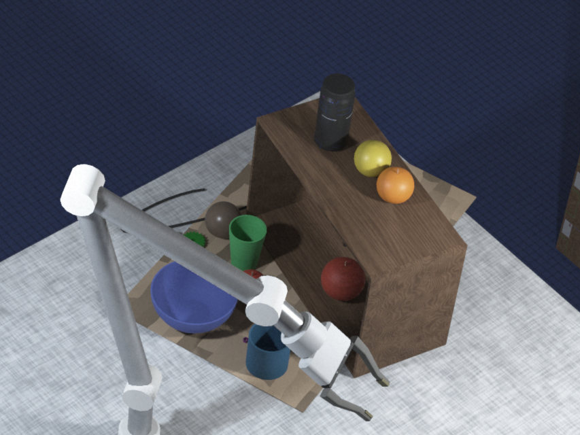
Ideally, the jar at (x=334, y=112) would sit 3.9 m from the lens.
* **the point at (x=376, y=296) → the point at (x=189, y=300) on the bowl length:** 0.41 m
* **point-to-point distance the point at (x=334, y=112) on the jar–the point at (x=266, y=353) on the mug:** 0.44 m
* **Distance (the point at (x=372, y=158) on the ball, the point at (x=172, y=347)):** 0.5 m
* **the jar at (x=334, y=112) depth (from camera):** 4.08 m
